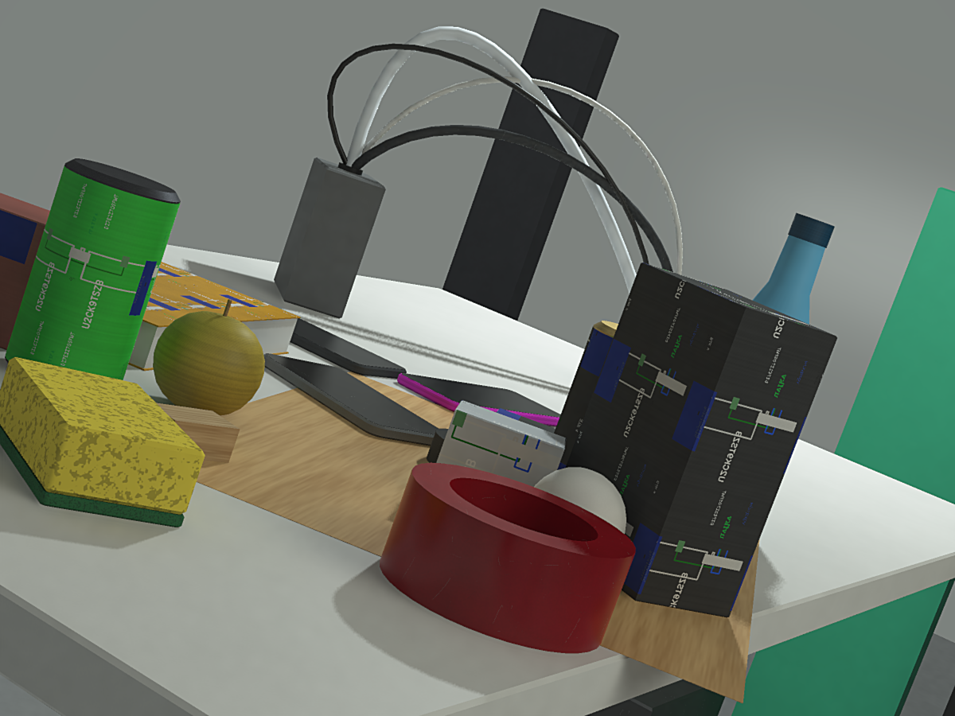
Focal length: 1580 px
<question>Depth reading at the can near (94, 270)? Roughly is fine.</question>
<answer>0.86 m.</answer>
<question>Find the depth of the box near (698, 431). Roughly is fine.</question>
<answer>0.84 m.</answer>
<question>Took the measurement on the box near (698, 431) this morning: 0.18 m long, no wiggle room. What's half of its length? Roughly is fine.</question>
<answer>0.09 m.</answer>
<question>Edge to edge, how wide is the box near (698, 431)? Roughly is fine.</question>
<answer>0.13 m.</answer>
